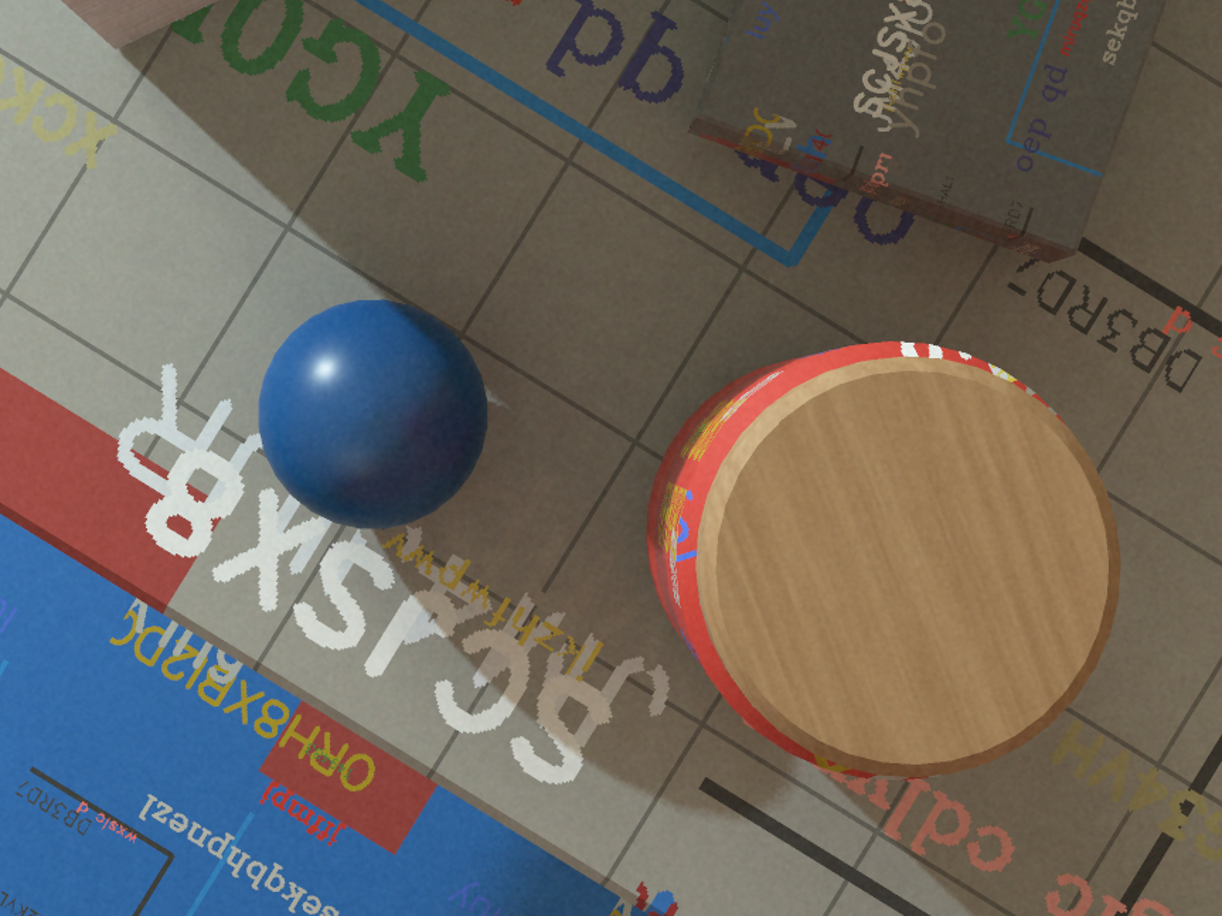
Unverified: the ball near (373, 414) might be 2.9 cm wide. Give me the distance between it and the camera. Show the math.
Real span ≈ 3.9 cm
Edge pixels: (258, 414), (486, 414)
Apparent span = 486 − 258 = 228 px
Focal length ≈ 3080 px
Distance from the camera = focal length × real span ÷ apparent span = 3080 × 3.9 ÷ 228 = 52.7 cm
